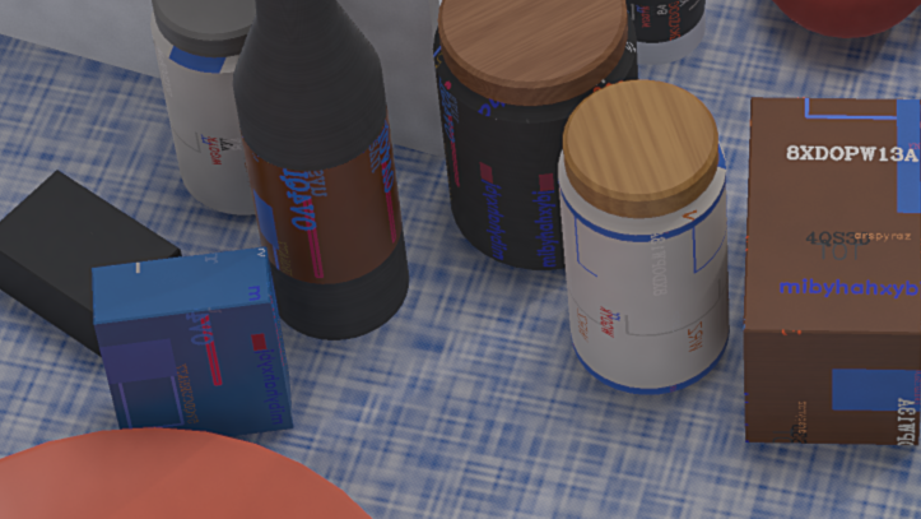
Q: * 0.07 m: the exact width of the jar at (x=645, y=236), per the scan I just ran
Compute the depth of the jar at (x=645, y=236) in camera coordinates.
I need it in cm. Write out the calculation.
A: Physical size = 7.0 cm (given)
Edge pixels: (564, 240), (727, 235)
Apparent size = √((727 - 564)² + (240 - 235)²) = 163 px
Focal length ≈ 3610 px
Depth = focal length × physical size / apparent size = 3610 × 7.0 / 163 = 155.0 cm
